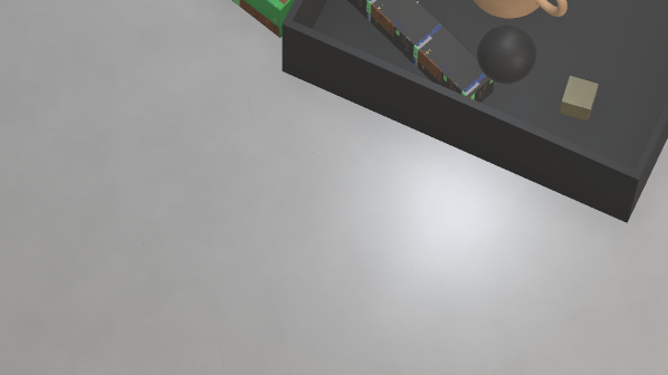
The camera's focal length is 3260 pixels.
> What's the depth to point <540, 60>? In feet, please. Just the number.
11.4
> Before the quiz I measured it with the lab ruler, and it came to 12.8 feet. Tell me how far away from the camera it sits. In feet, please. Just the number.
12.8
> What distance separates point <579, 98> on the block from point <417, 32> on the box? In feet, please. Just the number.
0.7
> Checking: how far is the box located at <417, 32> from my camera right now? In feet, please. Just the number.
12.7
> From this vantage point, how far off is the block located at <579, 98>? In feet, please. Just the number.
12.6
